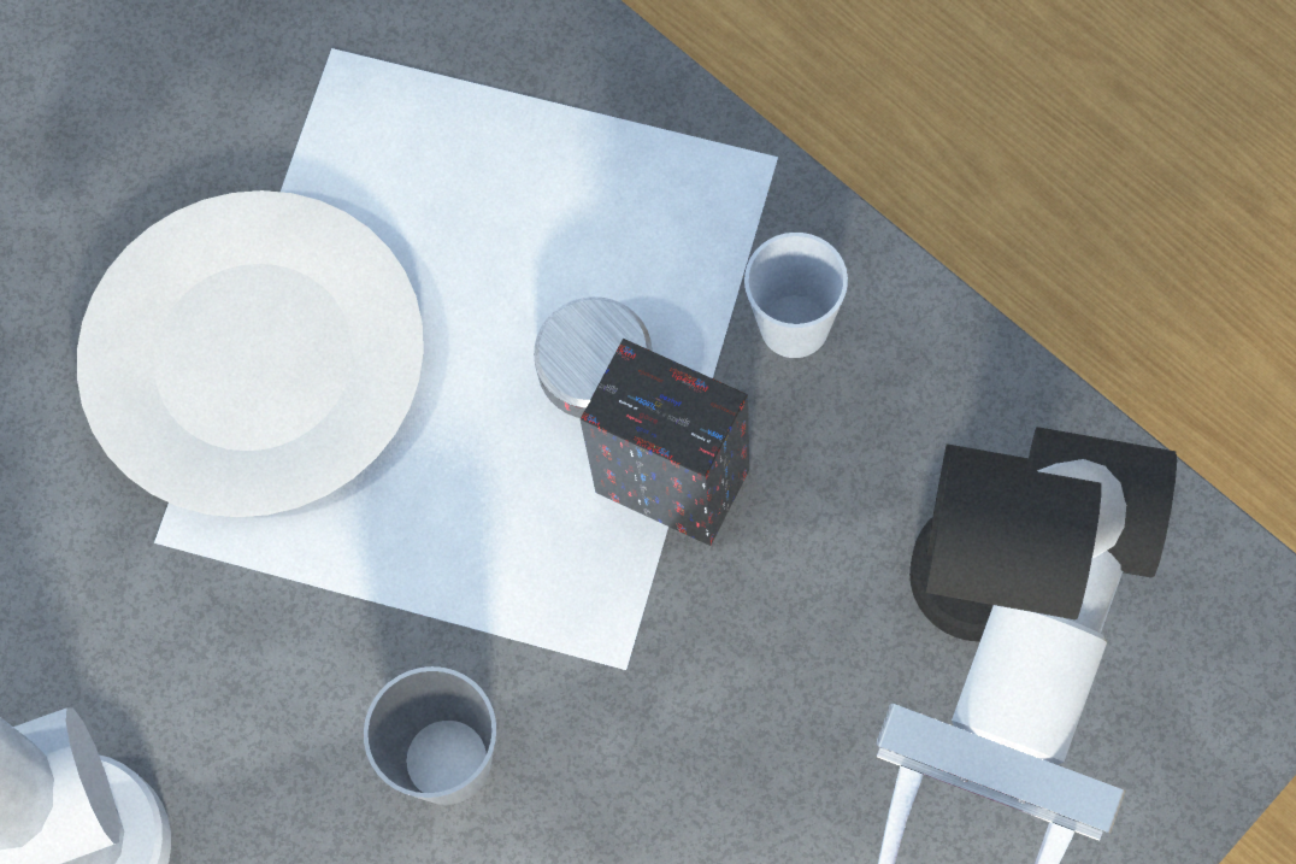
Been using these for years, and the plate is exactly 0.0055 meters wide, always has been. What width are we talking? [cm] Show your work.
0.0055 meters can't be right, so I'll go by the picture.
Depth ≈ 183.9 cm
Endpoints: (77, 353), (422, 353)
Size in the image = 422 − 77 = 345 px
Focal length ≈ 2530 px
Actual size = depth × size in the image / focal length = 183.9 × 345 / 2530 = 25.1 cm
